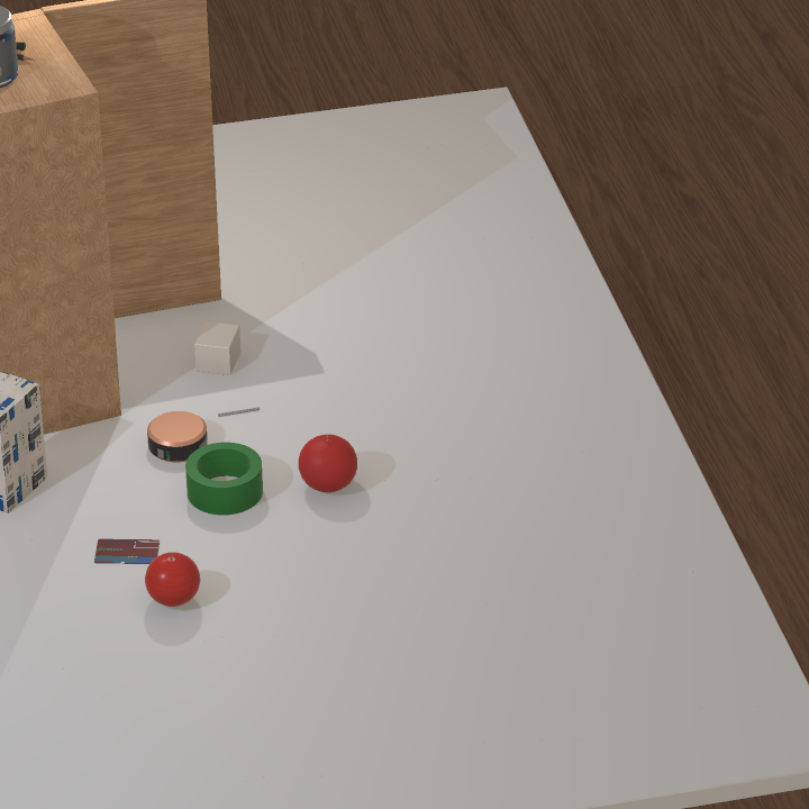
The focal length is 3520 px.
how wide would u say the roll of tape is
0.1 m wide.

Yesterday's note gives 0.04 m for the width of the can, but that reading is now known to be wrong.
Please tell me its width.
Close to 0.08 m.

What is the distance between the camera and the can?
It's roughly 5.01 m from the lens.

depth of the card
Around 4.85 m.

